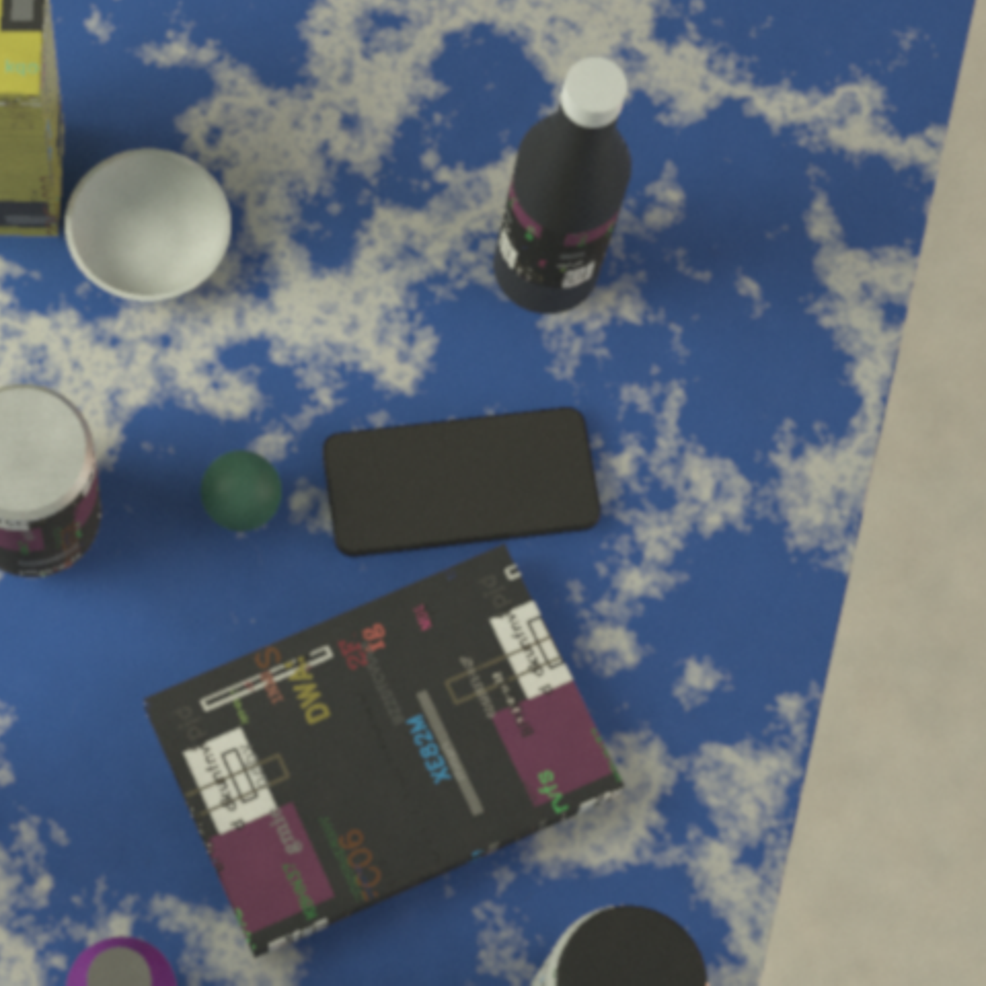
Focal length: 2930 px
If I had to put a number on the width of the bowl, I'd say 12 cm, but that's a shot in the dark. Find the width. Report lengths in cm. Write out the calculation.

Distance ≈ 163.7 cm
Opposite edges: (66, 224), (229, 224)
Apparent span = 229 - 66 = 163 px
Actual span = distance × apparent span / focal length = 163.7 × 163 / 2930 = 9.1 cm
